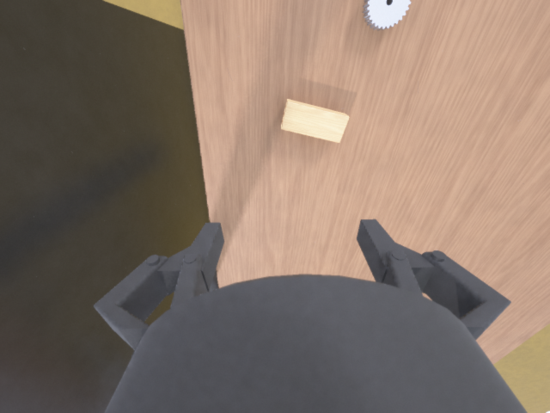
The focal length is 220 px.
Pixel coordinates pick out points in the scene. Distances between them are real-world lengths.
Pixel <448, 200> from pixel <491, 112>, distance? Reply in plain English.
A straight line from pixel <448, 200> to pixel <491, 112> would be 14.1 cm long.
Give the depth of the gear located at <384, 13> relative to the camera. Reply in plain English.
Seen from the camera, the gear located at <384, 13> lies at a depth of 23.1 cm.
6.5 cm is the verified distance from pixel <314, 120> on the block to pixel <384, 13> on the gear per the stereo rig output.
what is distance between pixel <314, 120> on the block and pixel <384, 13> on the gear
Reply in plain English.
Taking depth into account, pixel <314, 120> on the block and pixel <384, 13> on the gear are 6.5 cm apart.
